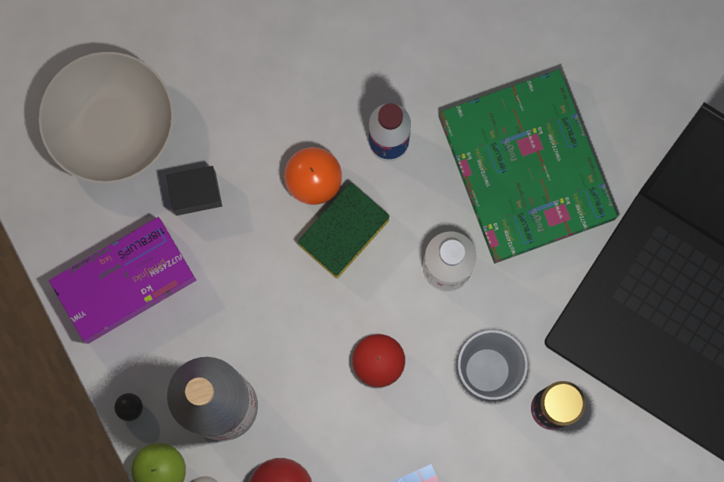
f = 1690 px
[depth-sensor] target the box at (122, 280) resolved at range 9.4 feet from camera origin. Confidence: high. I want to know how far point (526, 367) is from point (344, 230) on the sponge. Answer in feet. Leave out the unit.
1.3

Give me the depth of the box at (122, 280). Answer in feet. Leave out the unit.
9.4

